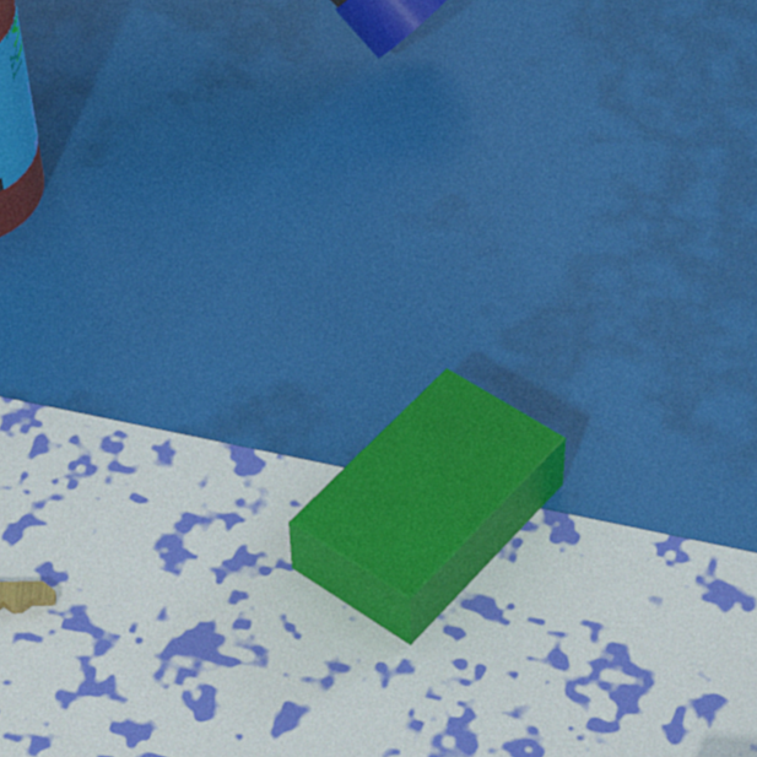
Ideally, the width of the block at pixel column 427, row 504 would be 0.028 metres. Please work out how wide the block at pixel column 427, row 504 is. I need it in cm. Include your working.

Depth ≈ 55.2 cm
Edges: (368, 445), (490, 561)
Span in the image = √((490 − 368)² + (561 − 445)²) = 168 px
Focal length ≈ 2480 px
Actual span = depth × span in the image ÷ focal length = 55.2 × 168 ÷ 2480 = 3.7 cm
